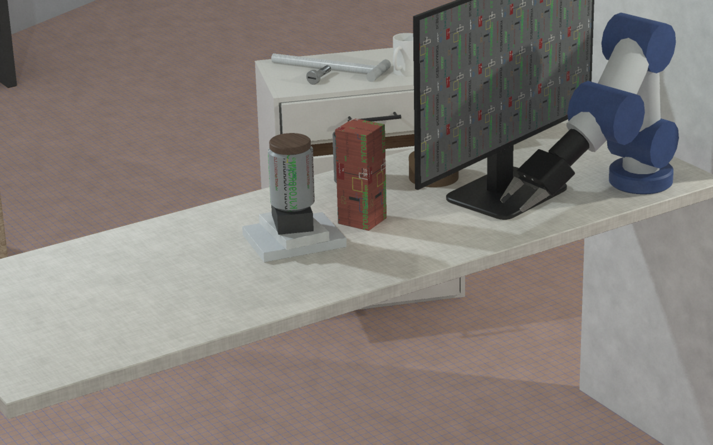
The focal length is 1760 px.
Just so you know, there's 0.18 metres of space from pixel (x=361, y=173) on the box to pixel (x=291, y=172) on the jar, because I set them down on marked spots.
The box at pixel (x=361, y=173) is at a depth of 3.71 metres.
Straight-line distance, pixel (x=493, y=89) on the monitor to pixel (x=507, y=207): 0.26 metres.
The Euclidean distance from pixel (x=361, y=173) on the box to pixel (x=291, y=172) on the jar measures 0.18 metres.
